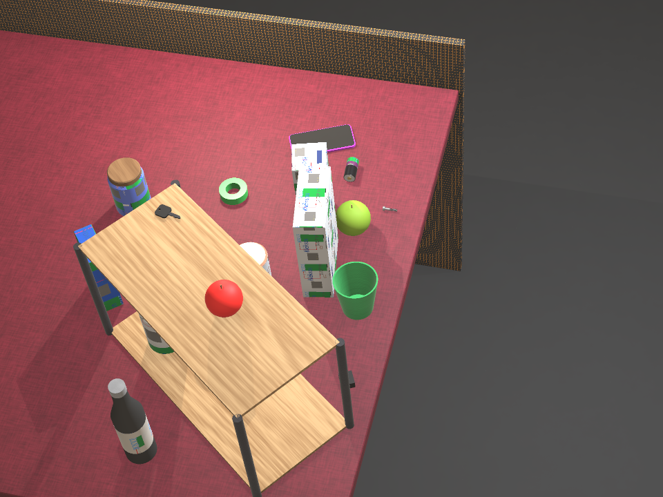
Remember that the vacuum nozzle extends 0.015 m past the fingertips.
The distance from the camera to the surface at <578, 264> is 3.47 m.
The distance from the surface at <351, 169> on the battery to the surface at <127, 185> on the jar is 0.48 m.
